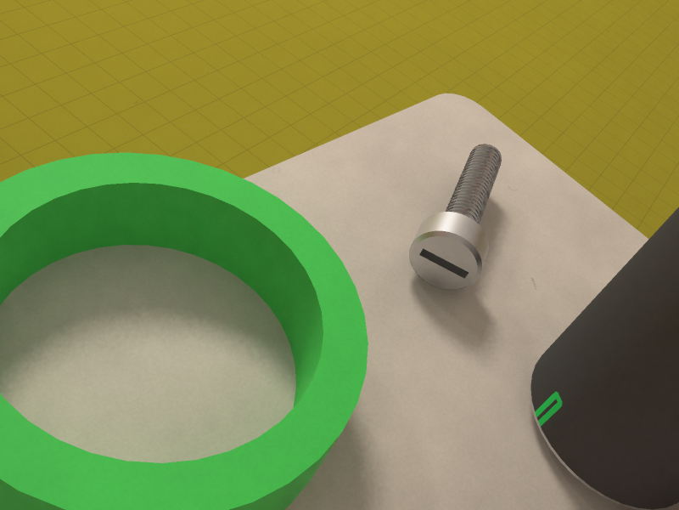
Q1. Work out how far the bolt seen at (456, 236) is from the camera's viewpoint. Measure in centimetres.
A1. 21

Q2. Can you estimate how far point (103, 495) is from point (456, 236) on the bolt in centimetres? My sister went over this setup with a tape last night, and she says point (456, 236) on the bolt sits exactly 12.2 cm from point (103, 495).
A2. 12.2

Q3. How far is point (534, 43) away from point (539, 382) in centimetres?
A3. 22.4

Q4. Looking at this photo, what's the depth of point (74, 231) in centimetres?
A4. 18.4

